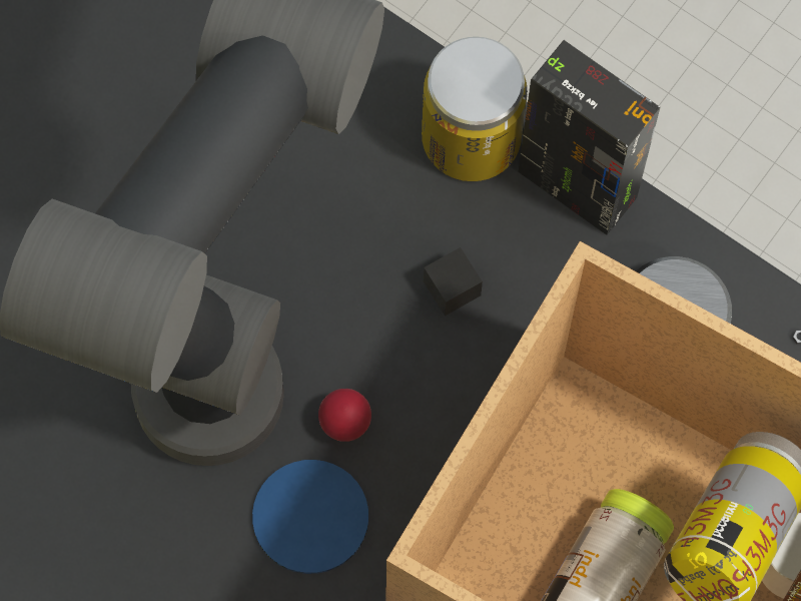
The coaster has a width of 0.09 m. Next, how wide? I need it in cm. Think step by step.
True size = 9.0 cm (from the question)
So the width is 9.0 cm.
